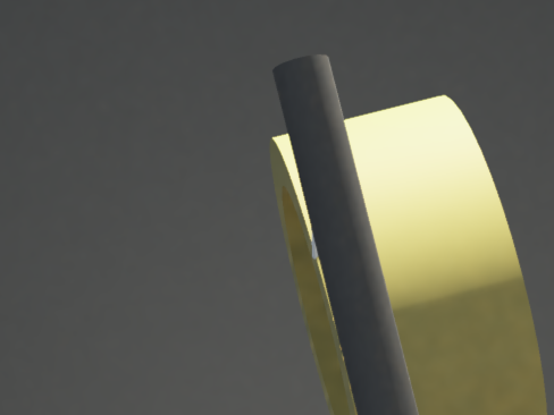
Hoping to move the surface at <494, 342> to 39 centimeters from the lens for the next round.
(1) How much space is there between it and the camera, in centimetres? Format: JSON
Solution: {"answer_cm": 45}
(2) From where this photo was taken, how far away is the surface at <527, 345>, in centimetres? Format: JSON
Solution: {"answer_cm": 45.1}
